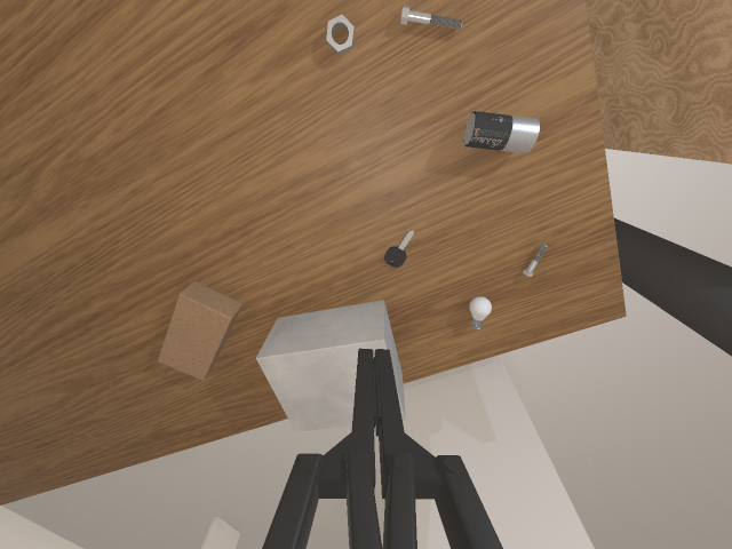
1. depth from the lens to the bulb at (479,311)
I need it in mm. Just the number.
307
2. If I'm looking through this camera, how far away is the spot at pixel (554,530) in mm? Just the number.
944
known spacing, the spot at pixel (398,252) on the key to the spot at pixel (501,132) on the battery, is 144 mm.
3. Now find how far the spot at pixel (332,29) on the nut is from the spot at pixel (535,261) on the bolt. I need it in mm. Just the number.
287
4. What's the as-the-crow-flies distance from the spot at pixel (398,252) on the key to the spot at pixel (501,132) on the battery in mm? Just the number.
144
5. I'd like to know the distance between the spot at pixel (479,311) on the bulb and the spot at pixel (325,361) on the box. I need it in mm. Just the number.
179
